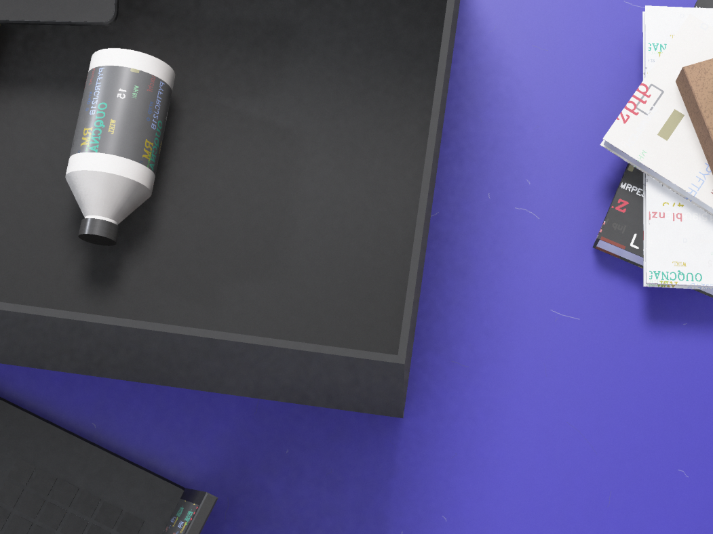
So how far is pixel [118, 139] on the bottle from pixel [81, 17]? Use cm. The distance is about 11.3 cm.
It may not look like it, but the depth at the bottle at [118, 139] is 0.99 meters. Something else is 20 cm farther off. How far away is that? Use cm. That comes to 119 cm.
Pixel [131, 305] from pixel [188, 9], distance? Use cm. 26.6 cm
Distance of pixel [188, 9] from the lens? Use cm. 109.3 cm.
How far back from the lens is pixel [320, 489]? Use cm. The depth is 98.2 cm.
